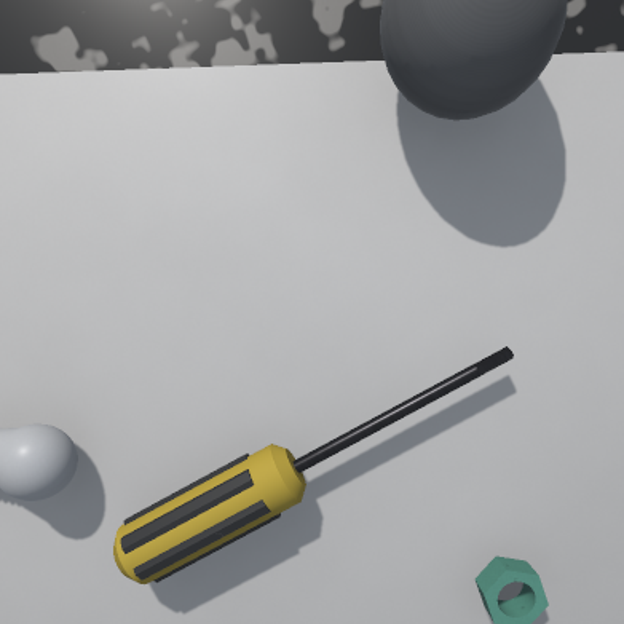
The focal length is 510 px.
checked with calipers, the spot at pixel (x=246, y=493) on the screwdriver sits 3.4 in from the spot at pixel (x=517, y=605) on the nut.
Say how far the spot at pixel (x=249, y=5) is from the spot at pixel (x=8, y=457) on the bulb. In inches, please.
5.2 in.
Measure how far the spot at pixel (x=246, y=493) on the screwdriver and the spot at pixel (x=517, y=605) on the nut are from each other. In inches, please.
3.4 in.
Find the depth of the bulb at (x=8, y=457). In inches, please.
4.9 in.
